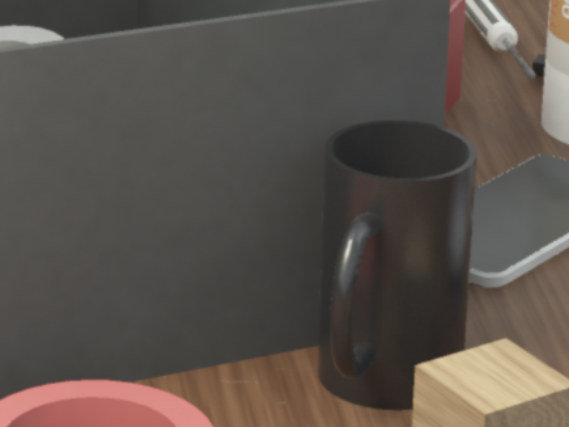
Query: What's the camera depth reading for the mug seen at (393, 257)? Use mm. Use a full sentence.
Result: Along the camera's viewing axis, the mug seen at (393, 257) is 1126 millimeters out.
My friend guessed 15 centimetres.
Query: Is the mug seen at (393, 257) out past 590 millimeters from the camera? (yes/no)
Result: yes
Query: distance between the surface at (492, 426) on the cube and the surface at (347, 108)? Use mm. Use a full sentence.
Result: The straight-line distance between the surface at (492, 426) on the cube and the surface at (347, 108) is 180 millimeters.
